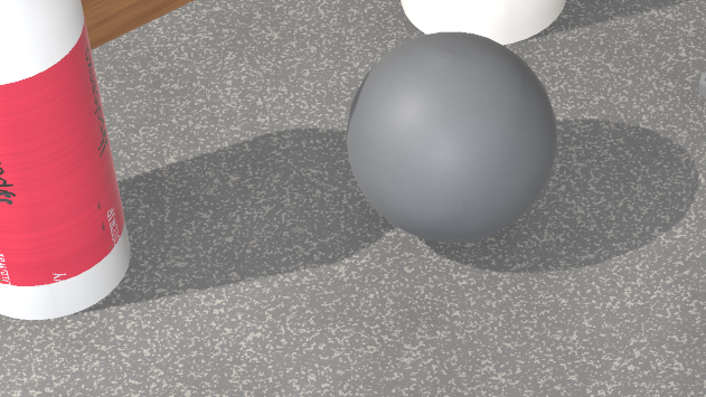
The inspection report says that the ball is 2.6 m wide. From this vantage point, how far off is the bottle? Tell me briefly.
0.742 m, roughly.
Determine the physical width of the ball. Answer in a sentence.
Roughly 0.065 m. The 2.6 m figure must have the wrong number or unit.
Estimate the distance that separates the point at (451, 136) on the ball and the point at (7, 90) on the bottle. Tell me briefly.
~0.132 m
